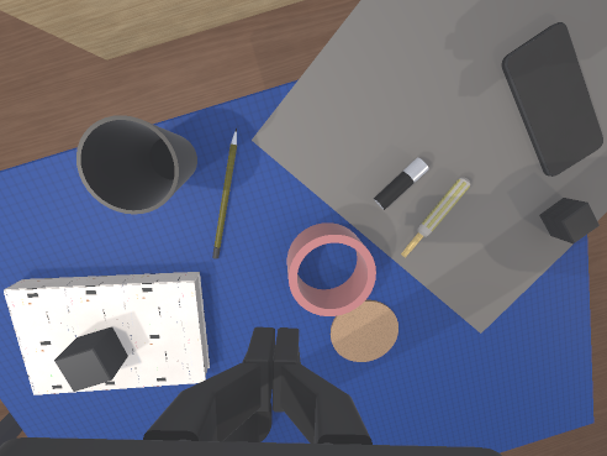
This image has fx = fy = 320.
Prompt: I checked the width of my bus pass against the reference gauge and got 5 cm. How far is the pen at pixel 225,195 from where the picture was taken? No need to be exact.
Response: Approximately 35 cm

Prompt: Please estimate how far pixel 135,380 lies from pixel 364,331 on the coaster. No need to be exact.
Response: Approximately 28 cm

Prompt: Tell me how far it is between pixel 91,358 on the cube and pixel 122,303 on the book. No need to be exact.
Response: Approximately 6 cm

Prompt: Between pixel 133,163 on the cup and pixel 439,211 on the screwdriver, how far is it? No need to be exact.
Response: Approximately 32 cm

